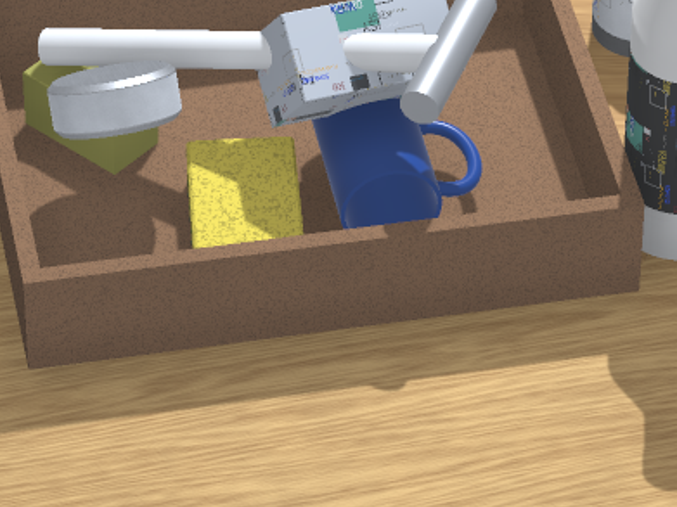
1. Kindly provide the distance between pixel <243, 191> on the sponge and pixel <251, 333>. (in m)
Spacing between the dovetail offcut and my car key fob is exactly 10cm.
0.11 meters.
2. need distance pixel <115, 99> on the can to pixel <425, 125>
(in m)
0.22 meters.
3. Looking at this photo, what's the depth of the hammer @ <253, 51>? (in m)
2.95 meters.
